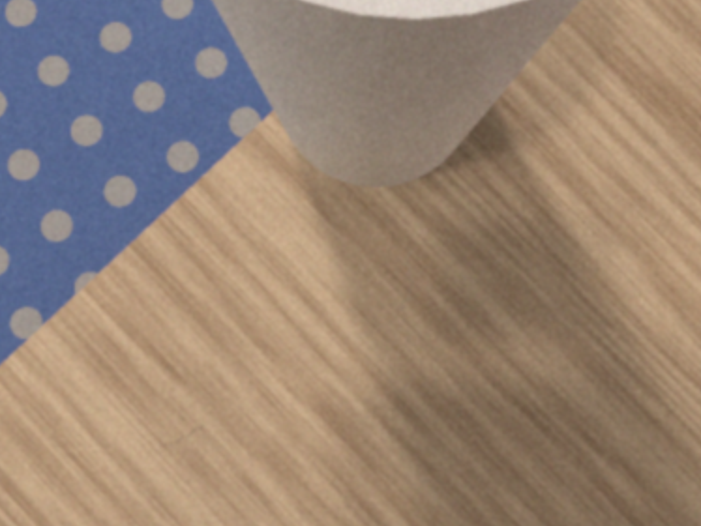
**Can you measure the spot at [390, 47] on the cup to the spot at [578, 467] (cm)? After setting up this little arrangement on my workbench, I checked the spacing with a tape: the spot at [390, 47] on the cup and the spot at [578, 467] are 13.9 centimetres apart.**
13.9 centimetres

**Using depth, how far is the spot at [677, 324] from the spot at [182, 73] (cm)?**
15 centimetres

